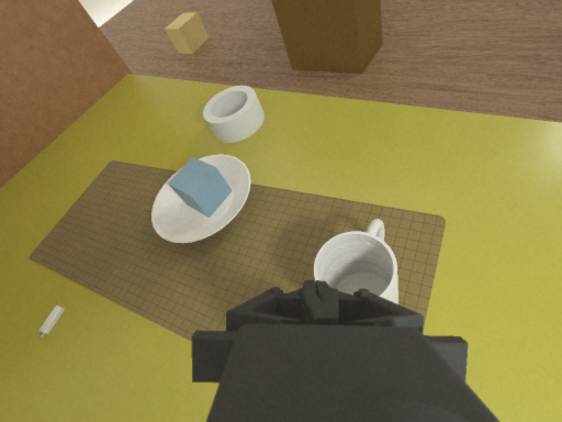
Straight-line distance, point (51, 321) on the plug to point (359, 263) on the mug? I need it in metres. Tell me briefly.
0.465m or so.
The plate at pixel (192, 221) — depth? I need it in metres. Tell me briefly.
Close to 0.508m.
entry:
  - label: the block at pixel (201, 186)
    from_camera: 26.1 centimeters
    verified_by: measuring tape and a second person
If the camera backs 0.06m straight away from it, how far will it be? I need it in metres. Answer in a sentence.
That comes to 0.321m.
